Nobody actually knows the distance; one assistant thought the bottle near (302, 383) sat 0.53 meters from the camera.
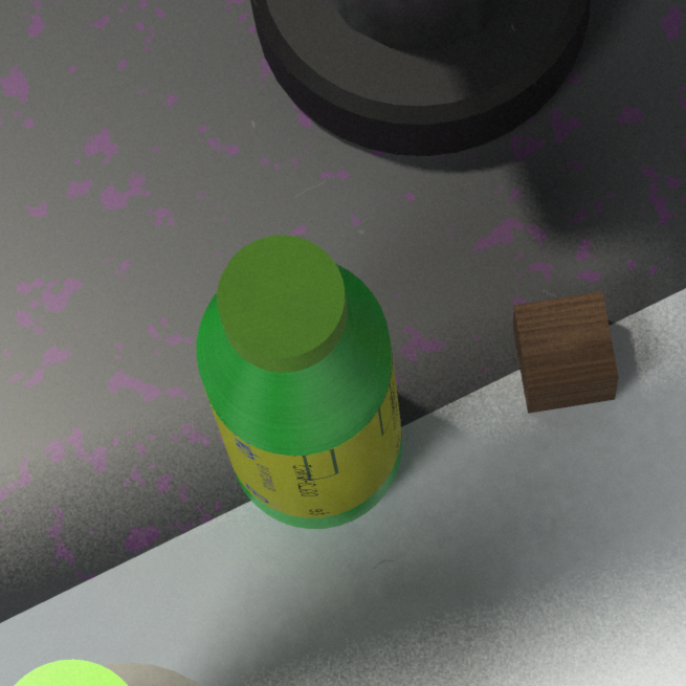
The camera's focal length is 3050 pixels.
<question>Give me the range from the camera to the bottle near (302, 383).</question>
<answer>~0.73 meters</answer>
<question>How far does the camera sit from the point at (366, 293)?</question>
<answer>~0.75 meters</answer>
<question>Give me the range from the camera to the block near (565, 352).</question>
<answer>~0.83 meters</answer>
